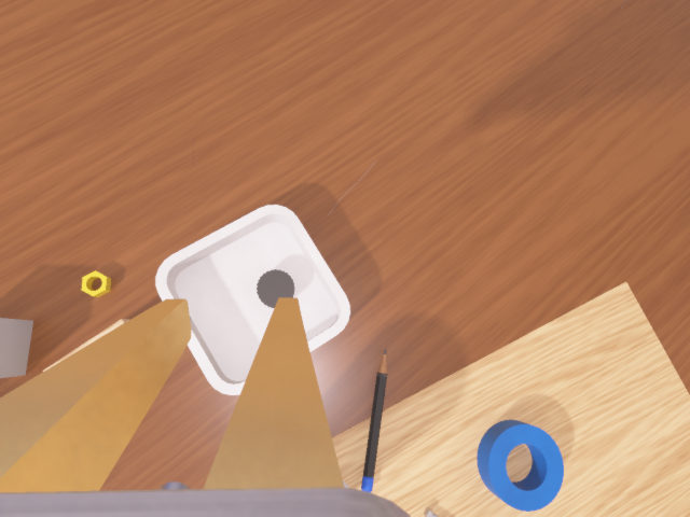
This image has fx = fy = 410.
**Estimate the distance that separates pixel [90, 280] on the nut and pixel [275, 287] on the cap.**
134 mm.

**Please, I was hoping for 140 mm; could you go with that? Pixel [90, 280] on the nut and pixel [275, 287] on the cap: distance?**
134 mm.

